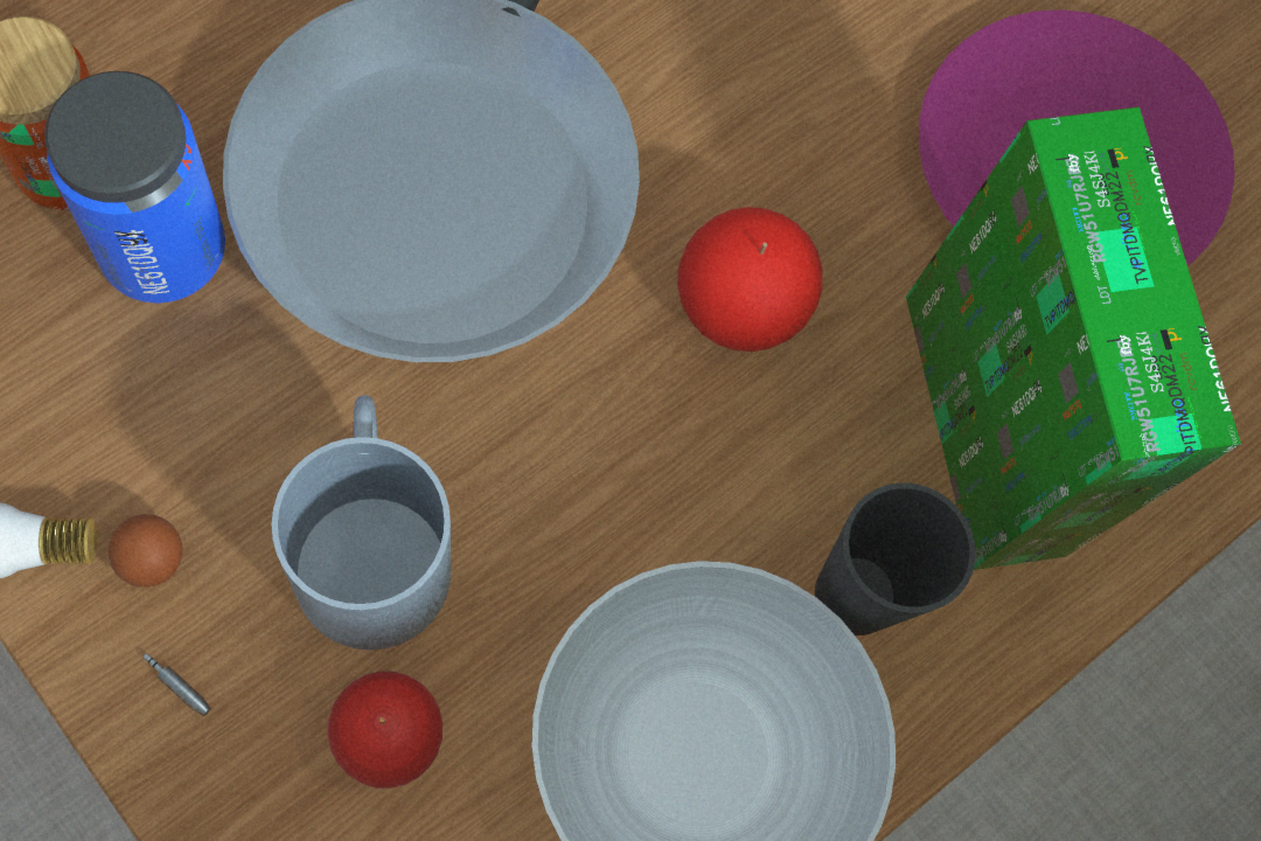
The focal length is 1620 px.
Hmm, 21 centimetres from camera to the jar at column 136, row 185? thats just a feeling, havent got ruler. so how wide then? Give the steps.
Distance from the camera ≈ 84.0 cm
Opposite edges: (73, 218), (199, 155)
Apparent span = √((199 - 73)² + (218 - 155)²) = 141 px
Physical span = distance from the camera × apparent span / focal length = 84.0 × 141 / 1620 = 7.3 cm
